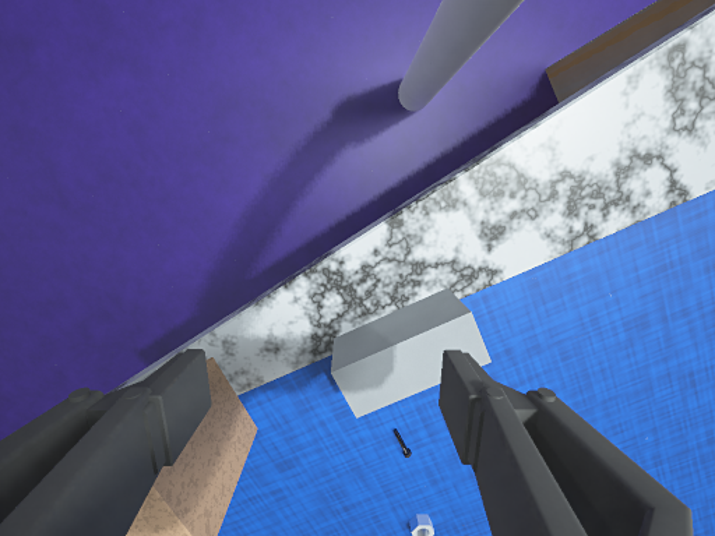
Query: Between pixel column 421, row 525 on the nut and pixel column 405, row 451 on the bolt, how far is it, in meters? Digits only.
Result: 0.082
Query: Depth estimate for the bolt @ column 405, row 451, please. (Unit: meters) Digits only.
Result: 0.265
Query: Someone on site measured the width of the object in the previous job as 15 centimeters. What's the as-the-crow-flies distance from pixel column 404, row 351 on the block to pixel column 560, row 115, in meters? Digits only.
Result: 0.19
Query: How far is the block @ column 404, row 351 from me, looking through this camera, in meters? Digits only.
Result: 0.193
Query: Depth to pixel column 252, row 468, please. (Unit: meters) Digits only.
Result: 0.272
